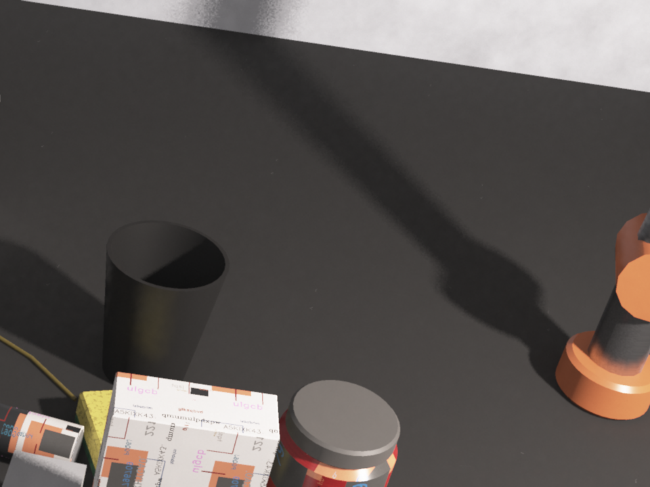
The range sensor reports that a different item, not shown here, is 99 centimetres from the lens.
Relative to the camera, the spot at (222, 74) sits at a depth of 148.9 centimetres.
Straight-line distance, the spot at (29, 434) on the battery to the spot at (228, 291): 28 centimetres.
